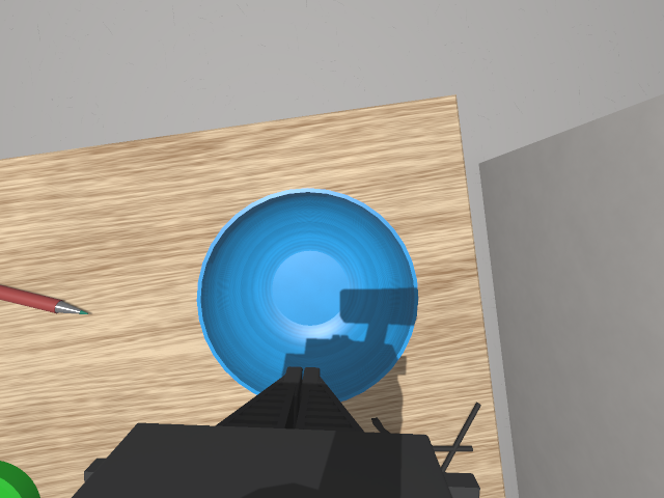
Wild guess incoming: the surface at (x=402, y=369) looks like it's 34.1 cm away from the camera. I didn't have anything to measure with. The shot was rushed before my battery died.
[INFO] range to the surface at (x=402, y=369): 36.7 cm
